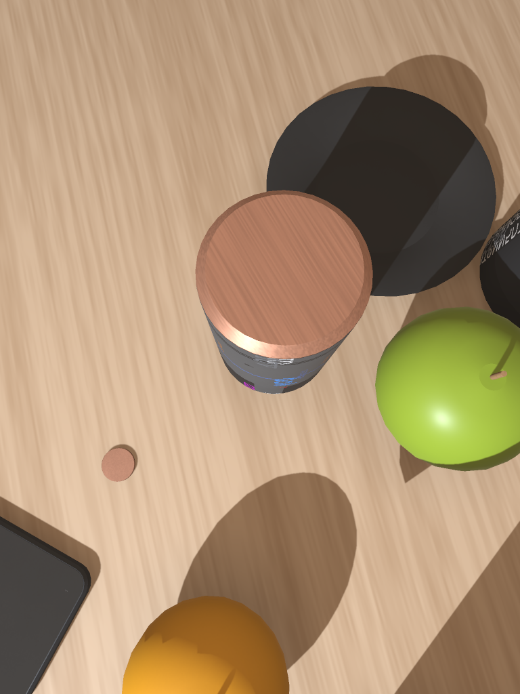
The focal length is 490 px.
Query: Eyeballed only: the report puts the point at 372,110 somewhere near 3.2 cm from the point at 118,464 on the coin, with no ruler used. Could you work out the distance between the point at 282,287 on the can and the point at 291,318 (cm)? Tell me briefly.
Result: 1.2 cm or so.
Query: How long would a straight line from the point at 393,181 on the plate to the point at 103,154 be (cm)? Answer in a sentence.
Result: My estimate is 18.9 cm.
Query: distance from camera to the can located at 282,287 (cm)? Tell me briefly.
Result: 17.8 cm from the camera.
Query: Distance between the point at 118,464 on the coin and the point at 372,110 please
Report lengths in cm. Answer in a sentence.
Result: I'd say 27 cm.
